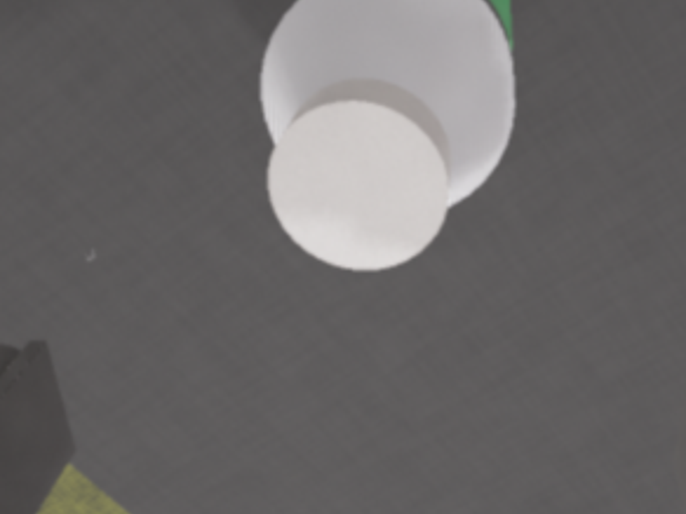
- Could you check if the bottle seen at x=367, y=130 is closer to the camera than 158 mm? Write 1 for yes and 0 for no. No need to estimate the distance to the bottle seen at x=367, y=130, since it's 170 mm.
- 0
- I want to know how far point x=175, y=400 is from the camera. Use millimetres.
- Approx. 428 mm
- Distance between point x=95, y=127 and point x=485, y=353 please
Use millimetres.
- Approx. 179 mm
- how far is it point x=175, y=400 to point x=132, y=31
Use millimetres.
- Approx. 163 mm
